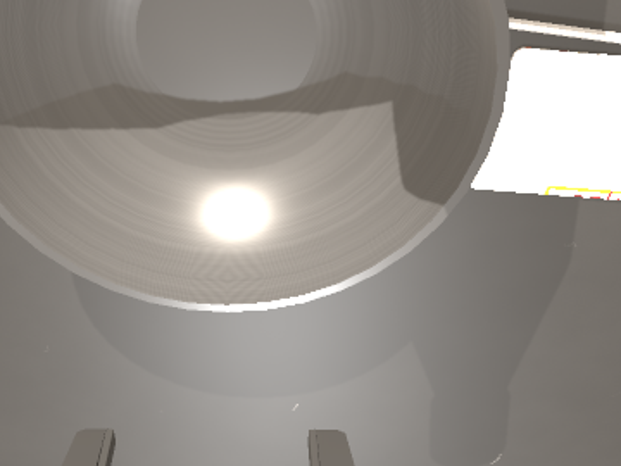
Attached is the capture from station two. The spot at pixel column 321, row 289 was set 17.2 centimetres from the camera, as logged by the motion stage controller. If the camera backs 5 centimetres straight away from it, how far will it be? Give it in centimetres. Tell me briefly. It works out to 22.2 centimetres.
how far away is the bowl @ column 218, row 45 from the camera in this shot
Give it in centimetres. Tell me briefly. It's 16.8 centimetres away.
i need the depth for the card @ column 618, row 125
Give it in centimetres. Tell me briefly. The depth is 19.7 centimetres.
